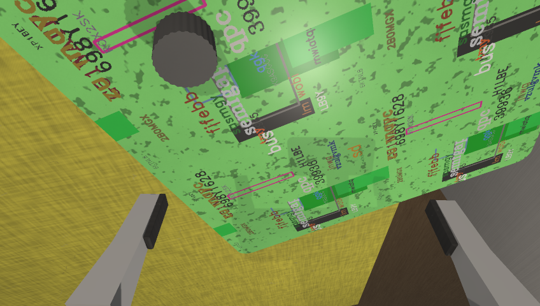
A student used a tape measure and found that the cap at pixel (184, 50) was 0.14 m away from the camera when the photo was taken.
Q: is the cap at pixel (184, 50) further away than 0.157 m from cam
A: nope
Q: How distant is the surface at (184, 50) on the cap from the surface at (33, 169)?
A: roughly 0.137 m
